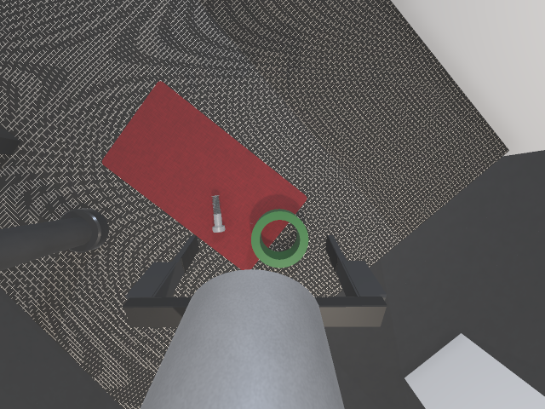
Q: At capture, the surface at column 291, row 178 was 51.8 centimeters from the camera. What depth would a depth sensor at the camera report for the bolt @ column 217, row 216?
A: 49.8 centimeters from the camera.
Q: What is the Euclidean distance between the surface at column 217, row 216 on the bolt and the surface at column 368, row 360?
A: 175.4 centimeters
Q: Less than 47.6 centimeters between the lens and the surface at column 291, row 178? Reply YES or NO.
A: NO
